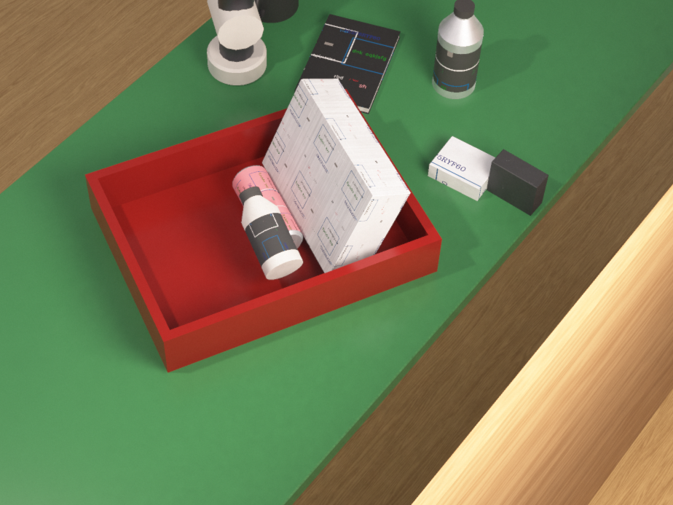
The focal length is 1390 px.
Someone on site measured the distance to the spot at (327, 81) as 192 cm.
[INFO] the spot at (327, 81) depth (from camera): 192 cm
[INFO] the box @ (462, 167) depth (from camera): 200 cm
